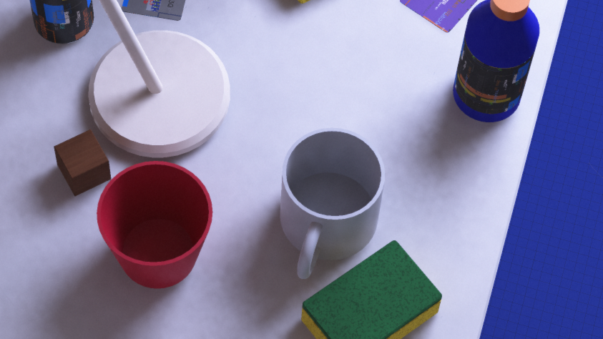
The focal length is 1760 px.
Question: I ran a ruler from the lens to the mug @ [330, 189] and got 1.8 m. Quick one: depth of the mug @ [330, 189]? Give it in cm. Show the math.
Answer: Depth ≈ 180.0 cm (from the question)
No estimate is needed, so the answer is 180.0 cm.
